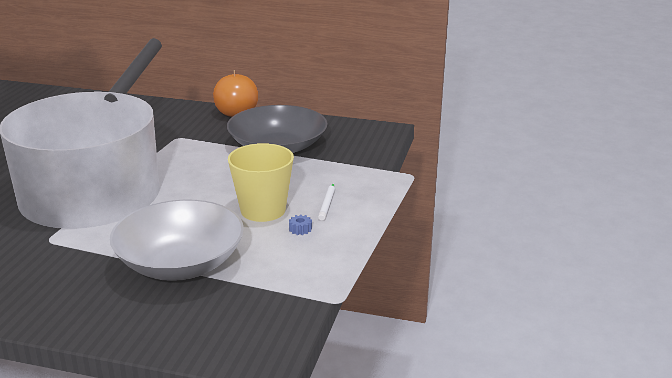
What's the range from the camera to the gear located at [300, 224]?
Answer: 103.4 centimeters
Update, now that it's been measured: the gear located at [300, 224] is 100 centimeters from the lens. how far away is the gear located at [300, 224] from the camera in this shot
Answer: 100 centimeters
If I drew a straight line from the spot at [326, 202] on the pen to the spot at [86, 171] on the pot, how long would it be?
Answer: 30.6 centimeters
